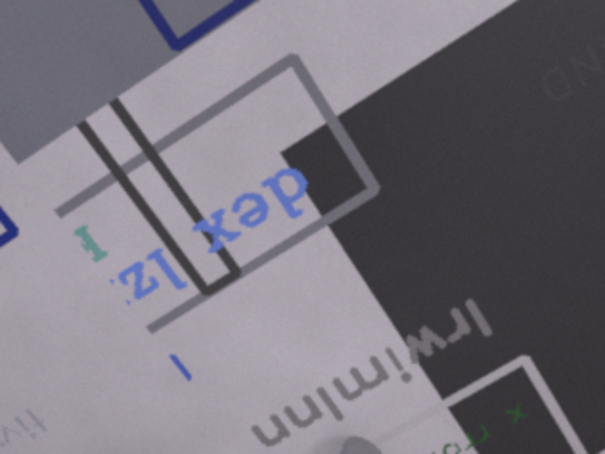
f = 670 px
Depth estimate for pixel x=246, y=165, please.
Roughly 14 centimetres

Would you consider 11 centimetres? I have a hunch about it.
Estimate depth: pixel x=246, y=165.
Roughly 14 centimetres

